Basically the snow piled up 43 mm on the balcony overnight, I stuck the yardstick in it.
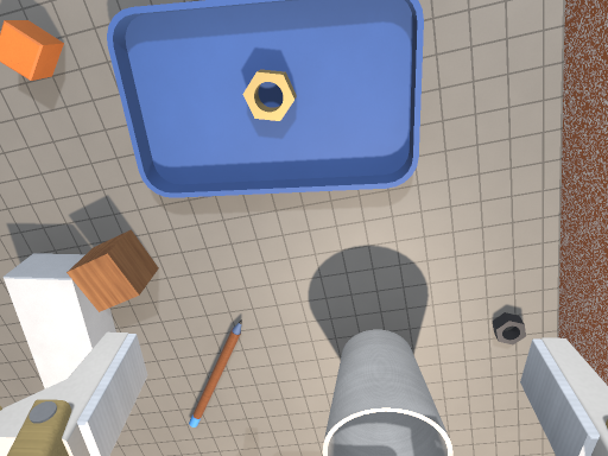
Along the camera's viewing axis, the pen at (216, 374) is 354 mm out.
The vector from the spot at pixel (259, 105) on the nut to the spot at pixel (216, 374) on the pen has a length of 219 mm.
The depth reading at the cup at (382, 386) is 269 mm.
